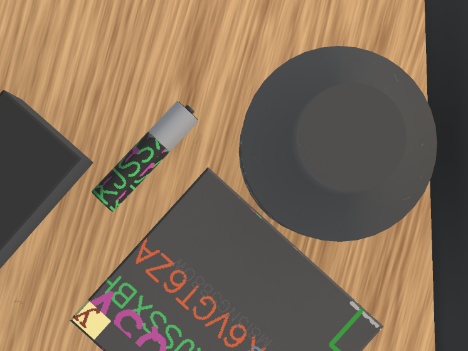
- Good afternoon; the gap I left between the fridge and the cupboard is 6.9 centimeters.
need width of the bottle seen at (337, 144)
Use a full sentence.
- Width-wise, the bottle seen at (337, 144) comes in at 5.9 centimeters.
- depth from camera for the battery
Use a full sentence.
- Along the camera's viewing axis, the battery is 107 centimeters out.
